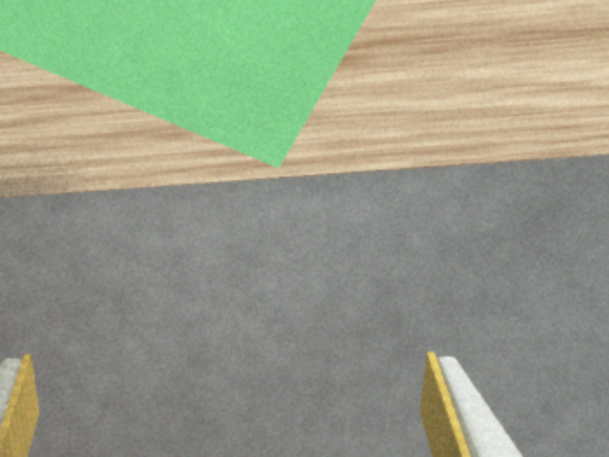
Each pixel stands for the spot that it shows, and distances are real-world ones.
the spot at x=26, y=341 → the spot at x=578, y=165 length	110 centimeters
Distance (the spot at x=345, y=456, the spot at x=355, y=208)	64 centimeters
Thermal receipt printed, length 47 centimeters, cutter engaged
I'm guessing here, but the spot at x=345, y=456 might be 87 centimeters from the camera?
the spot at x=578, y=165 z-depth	153 centimeters
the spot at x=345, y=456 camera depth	189 centimeters
